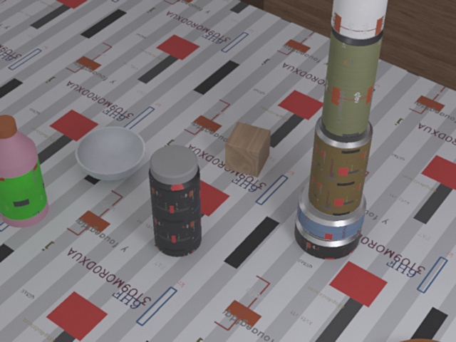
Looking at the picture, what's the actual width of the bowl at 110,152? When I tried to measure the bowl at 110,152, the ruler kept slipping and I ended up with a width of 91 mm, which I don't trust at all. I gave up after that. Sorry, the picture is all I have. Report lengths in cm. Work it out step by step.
Depth ≈ 115.0 cm
Edge pixels: (75, 153), (144, 153)
Size in pixels = 144 - 75 = 69 px
Focal length ≈ 820 px
True size = depth * size in pixels / focal length = 115.0 * 69 / 820 = 9.7 cm
